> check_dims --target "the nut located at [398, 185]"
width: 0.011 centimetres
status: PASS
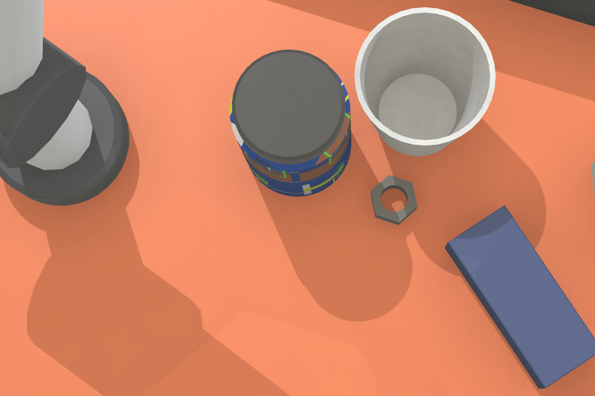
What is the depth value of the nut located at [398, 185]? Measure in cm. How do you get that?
0.011 centimetres can't be right, so I'll go by the picture.
Actual span ≈ 2.9 cm
Opposite edges: (371, 192), (416, 207)
Apparent span = √((416 - 371)² + (207 - 192)²) = 47 px
Focal length ≈ 1500 px
Distance = focal length × actual span / apparent span = 1500 × 2.9 / 47 = 92.6 cm
